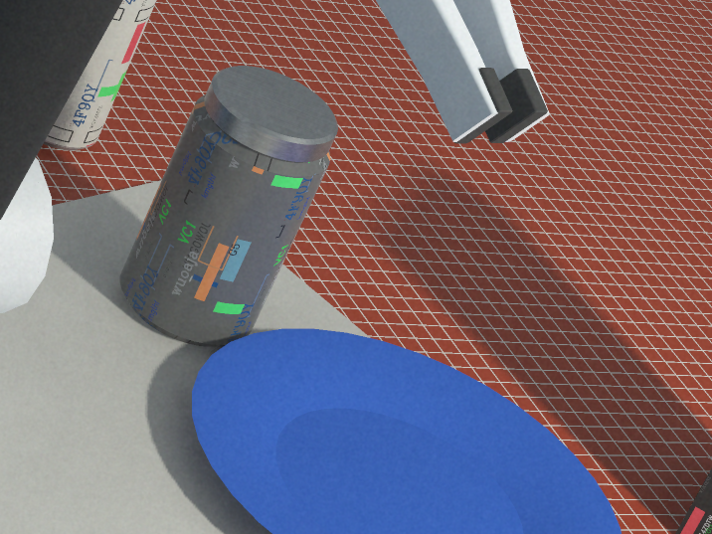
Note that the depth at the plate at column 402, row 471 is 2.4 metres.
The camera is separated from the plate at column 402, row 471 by 2.4 metres.
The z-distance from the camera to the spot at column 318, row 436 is 2.4 metres.
